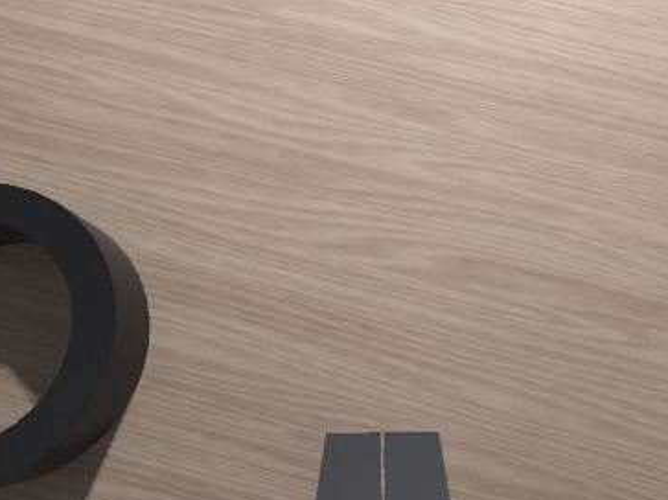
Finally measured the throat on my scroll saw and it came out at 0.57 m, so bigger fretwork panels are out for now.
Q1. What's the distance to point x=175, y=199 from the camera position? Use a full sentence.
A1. In camera coordinates, point x=175, y=199 has a depth of 0.205 m.

